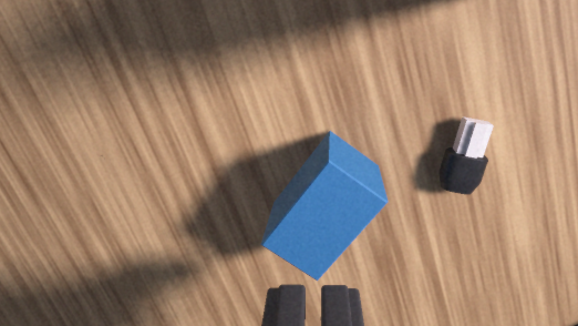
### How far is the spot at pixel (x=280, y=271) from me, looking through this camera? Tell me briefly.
About 21.9 cm from the camera.

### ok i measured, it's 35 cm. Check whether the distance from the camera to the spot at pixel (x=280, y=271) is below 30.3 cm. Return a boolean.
False

